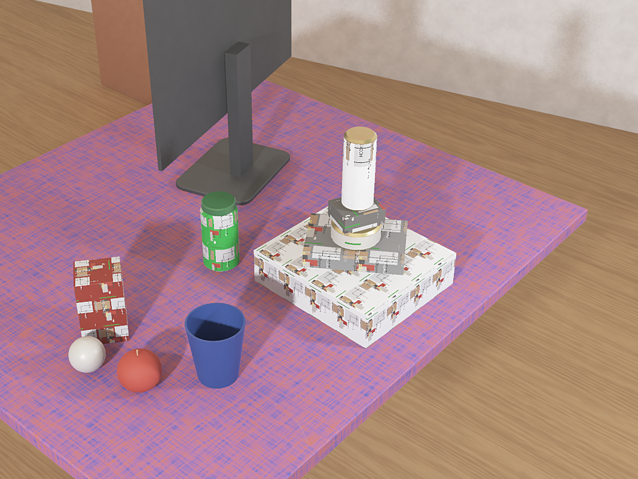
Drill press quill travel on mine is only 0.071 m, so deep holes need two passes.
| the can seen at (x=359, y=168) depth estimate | 1.56 m |
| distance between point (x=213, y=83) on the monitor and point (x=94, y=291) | 0.51 m |
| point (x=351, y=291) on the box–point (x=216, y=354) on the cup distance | 0.27 m |
